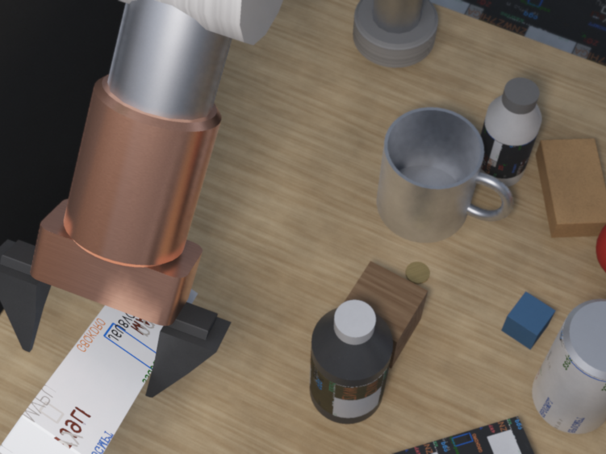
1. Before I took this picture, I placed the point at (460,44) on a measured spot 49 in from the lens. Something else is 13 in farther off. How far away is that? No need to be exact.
62 in.
